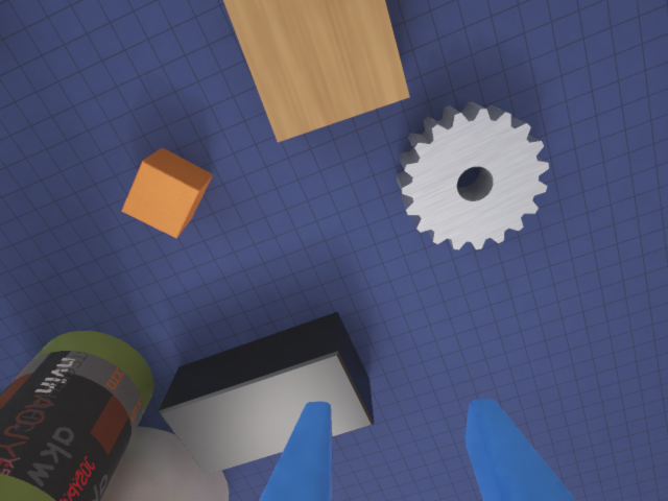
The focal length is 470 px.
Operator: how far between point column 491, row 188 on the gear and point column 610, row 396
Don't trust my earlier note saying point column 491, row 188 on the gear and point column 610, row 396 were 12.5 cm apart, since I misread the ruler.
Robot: 13.7 cm
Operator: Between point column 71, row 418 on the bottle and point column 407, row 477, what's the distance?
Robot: 17 cm
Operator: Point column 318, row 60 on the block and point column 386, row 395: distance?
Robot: 15.8 cm
